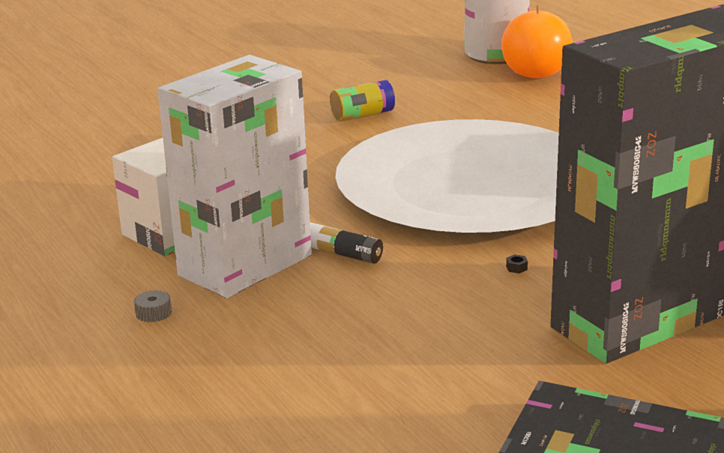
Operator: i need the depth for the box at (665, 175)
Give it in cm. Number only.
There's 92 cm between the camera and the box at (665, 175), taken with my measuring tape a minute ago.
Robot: 92
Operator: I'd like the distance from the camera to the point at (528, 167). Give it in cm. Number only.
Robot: 126
